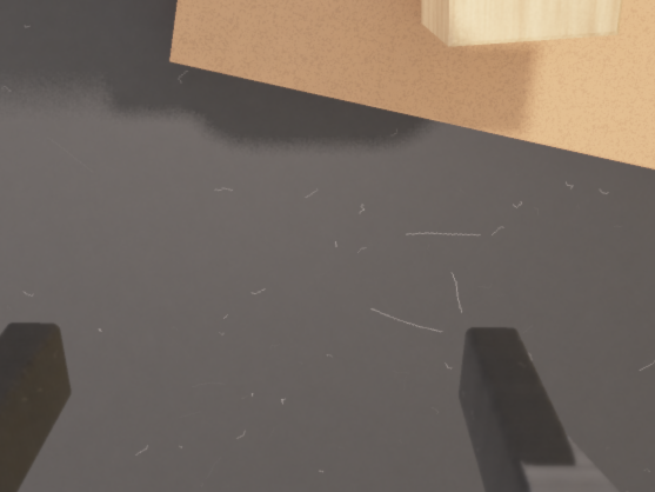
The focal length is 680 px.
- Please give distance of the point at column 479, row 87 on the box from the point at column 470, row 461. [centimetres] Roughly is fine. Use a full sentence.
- The point at column 479, row 87 on the box and the point at column 470, row 461 are 20 cm apart.
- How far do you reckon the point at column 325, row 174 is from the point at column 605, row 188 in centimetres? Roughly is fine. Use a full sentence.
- A straight line from the point at column 325, row 174 to the point at column 605, row 188 would be 12 cm long.
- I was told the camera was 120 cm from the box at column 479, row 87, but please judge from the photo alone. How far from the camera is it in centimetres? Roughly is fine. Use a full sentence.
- The distance between the lens and the box at column 479, row 87 is 24 cm.
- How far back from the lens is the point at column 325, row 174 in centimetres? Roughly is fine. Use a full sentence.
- Seen from the camera, the point at column 325, row 174 lies at a depth of 28 cm.
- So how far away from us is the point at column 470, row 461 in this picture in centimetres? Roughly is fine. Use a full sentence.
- The point at column 470, row 461 is at a depth of 35 cm.
